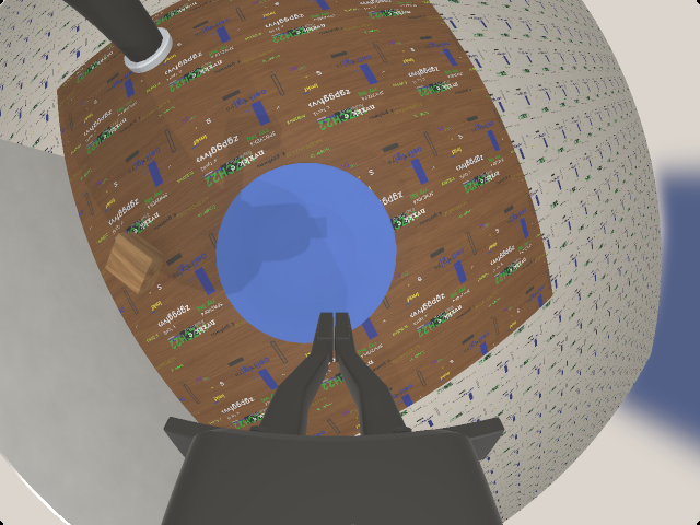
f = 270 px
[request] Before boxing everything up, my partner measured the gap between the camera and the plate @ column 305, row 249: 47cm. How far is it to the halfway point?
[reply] It works out to 23.5cm.
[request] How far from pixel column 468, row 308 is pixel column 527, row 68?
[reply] Straight line: 235.9cm.
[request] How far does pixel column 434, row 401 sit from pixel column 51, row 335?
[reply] I get 204.1cm.
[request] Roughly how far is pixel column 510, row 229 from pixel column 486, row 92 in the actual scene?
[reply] It comes to 34.4cm.
